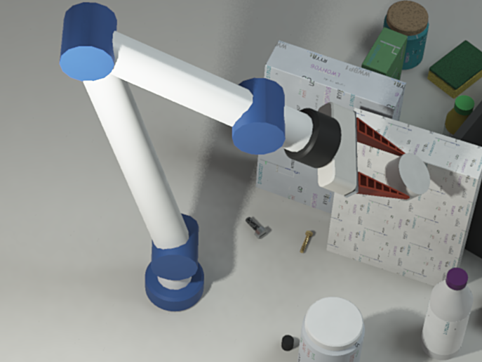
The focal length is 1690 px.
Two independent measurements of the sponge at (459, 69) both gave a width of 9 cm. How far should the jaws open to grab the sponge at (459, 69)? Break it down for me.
Actual size: about 9.0 cm (as stated)
No estimate is needed, so the answer is 9.0 cm.
